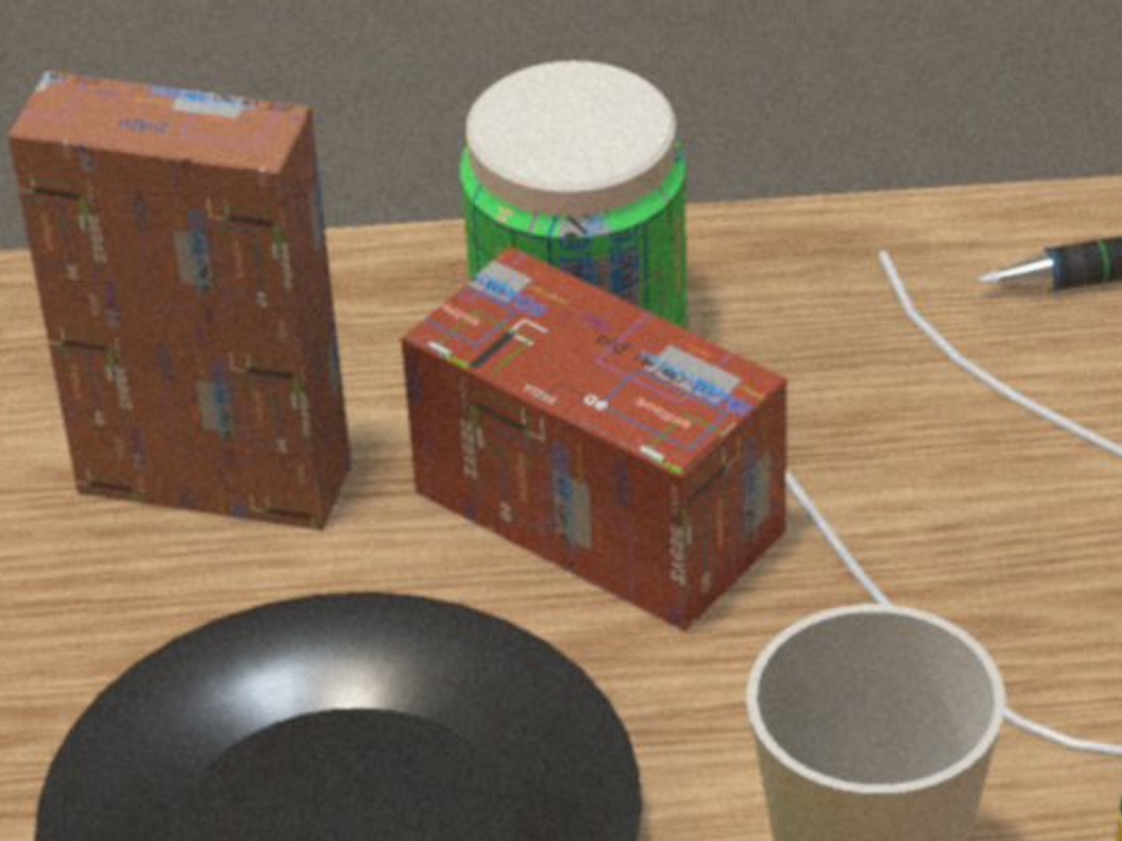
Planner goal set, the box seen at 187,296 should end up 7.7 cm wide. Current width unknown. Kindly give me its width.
about 9.9 cm
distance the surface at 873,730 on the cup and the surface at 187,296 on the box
about 27.8 cm
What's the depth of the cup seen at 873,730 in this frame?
about 111.3 cm
